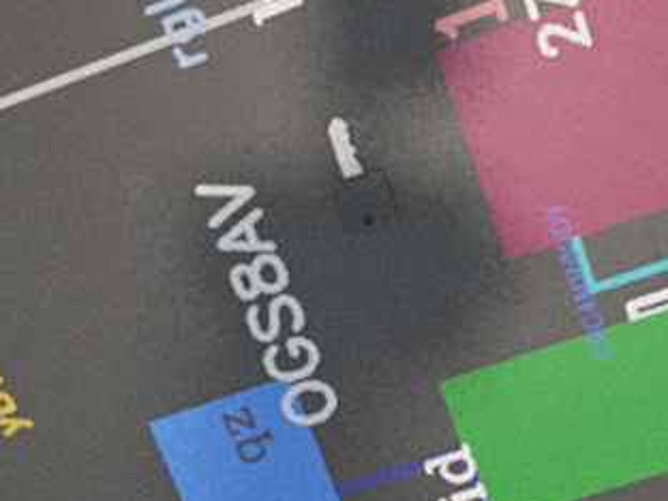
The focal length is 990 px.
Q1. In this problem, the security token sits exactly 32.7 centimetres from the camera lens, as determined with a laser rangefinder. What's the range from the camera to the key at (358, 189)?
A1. 34.3 centimetres.

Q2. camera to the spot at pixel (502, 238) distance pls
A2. 34.4 centimetres.

